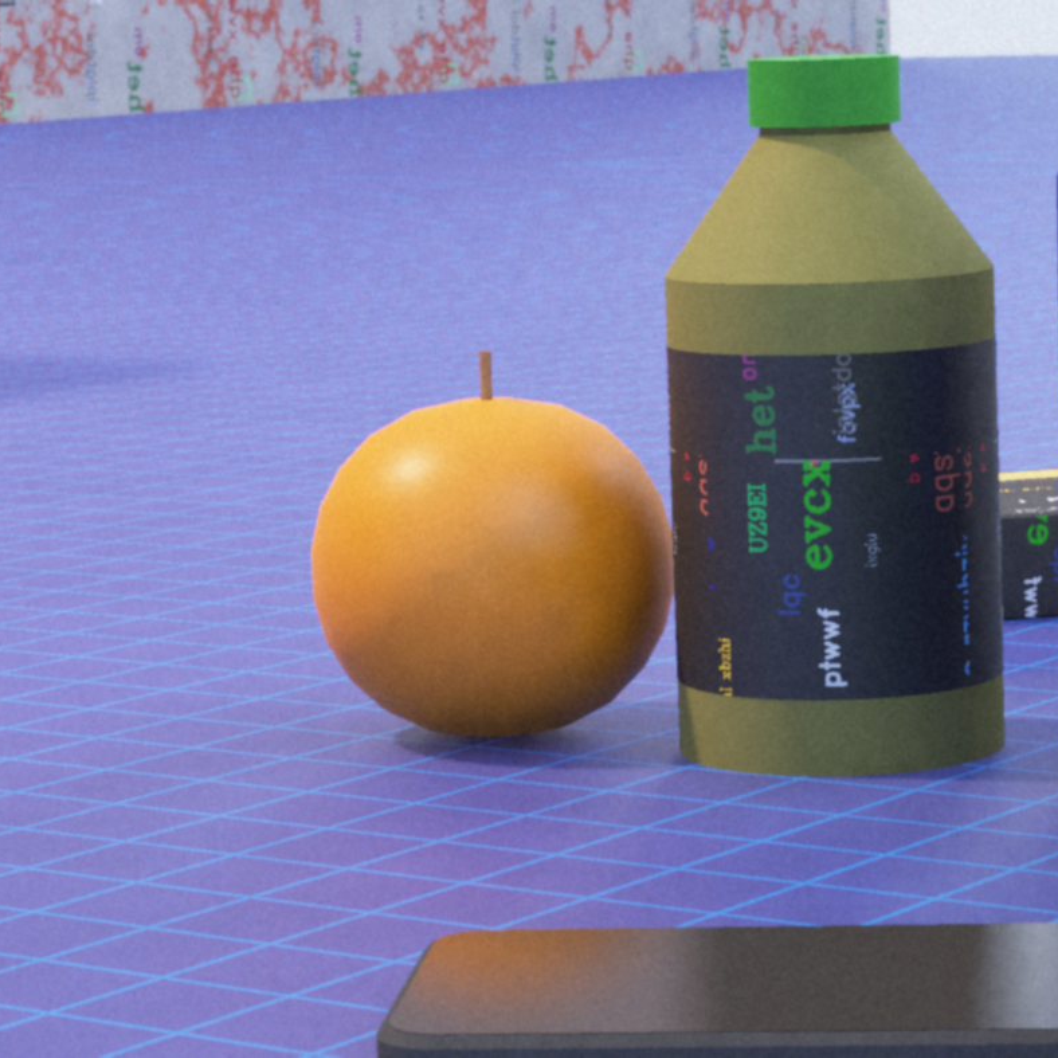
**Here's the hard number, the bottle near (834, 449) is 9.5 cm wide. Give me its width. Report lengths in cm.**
9.5 cm

